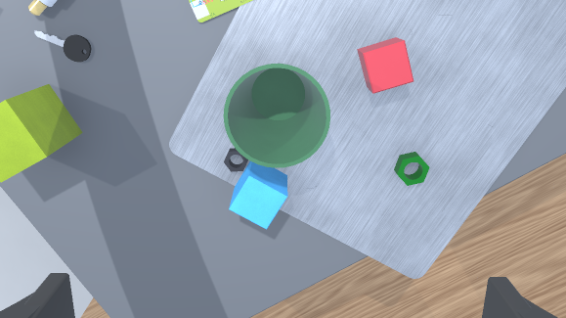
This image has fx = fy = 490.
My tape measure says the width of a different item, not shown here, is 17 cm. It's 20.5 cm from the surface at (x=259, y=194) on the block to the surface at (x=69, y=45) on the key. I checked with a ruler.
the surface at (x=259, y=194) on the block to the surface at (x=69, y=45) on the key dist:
20.5 cm.
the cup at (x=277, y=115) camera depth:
42.9 cm.
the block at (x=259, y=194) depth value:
40 cm.
